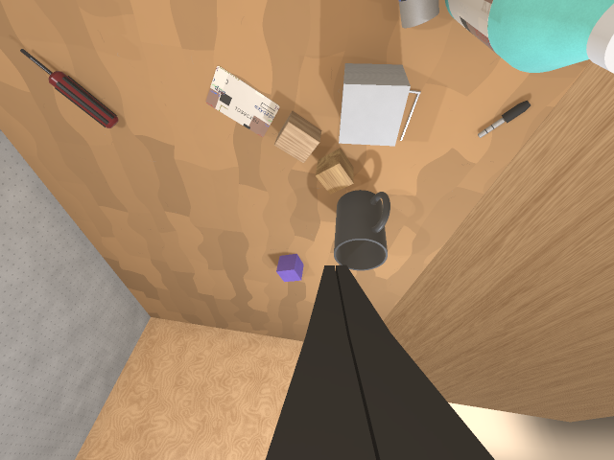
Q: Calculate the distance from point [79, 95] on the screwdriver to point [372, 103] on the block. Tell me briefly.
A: Roughly 37.7 centimetres in a straight line.
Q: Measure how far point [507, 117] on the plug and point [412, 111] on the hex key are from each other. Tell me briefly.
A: Around 10.8 centimetres.
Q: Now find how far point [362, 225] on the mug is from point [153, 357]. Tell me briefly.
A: Somewhere around 89.3 centimetres.
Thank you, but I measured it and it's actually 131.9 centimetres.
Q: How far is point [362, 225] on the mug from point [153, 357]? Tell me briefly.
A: I get 131.9 centimetres.
